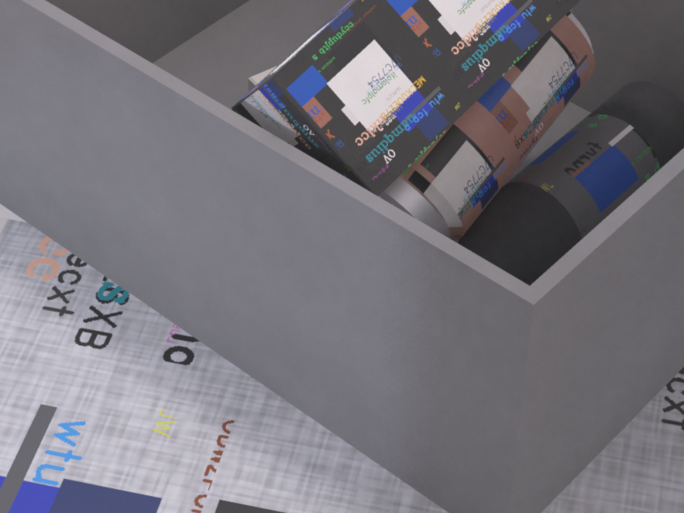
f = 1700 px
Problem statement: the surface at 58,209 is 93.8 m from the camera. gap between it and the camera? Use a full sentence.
Roughly 93.8 cm. The 93.8 m figure must have the wrong number or unit.
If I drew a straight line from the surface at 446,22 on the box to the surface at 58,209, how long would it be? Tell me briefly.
Just about 26.8 cm.
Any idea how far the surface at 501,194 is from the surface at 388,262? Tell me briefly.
They're about 17.4 cm apart.
